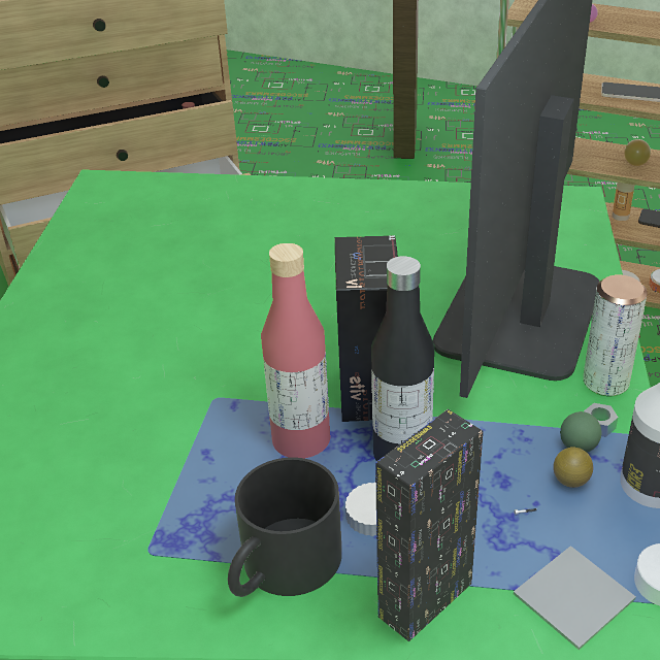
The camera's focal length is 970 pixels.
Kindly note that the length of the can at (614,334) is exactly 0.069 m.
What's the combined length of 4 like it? 0.276 m
